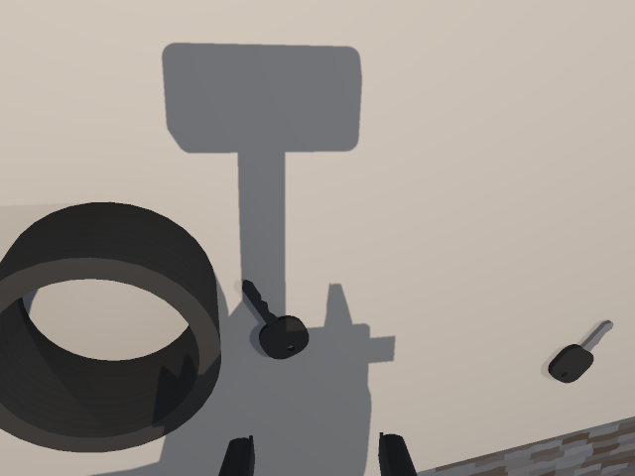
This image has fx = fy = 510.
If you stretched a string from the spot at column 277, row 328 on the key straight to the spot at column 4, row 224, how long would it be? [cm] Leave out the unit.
12.9
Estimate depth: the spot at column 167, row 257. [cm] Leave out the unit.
19.4
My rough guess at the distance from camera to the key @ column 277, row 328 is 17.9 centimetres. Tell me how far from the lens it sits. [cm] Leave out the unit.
25.9
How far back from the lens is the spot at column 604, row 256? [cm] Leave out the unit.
28.7
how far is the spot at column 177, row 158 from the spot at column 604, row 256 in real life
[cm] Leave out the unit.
23.7
